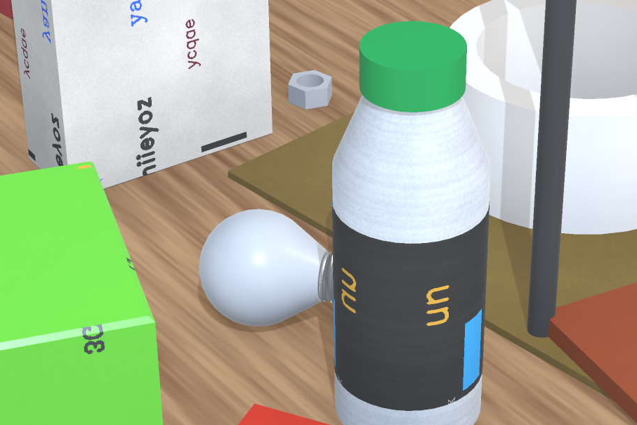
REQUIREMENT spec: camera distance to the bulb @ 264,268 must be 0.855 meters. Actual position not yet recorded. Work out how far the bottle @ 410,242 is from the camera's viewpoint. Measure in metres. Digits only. 0.53
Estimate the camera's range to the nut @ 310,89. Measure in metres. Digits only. 0.747
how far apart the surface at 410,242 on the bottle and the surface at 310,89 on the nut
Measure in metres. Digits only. 0.226
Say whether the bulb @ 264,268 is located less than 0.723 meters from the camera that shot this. Yes
